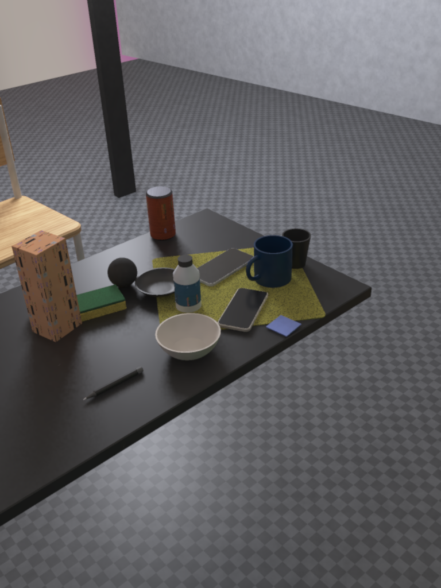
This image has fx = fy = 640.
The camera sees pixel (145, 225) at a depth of 3.27 m.
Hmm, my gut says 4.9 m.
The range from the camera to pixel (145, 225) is 3.27 m.
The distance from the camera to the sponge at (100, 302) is 1.34 m.
